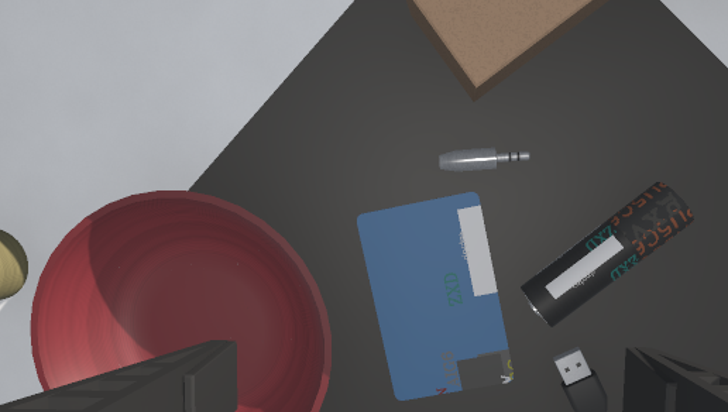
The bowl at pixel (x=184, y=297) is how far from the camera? 9.4 in.
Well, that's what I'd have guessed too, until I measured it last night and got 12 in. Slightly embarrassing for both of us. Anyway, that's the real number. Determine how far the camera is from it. 12 in.
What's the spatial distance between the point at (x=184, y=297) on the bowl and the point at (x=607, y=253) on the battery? 9.1 in.
